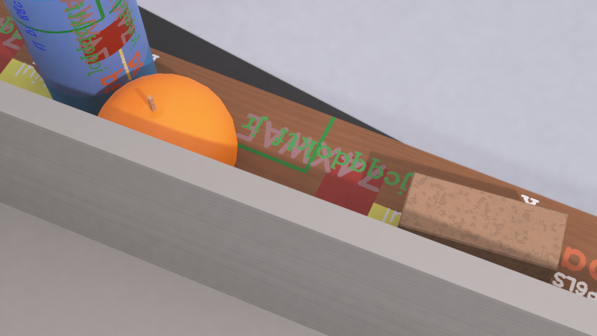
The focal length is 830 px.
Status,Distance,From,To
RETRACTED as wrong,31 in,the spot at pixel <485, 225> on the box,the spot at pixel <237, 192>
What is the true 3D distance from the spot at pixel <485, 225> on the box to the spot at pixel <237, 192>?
It comes to 5 in.
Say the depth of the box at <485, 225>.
About 15 in from the camera.
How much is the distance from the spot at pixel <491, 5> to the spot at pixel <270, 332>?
My estimate is 53 in.
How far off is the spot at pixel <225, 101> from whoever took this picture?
19 in or so.
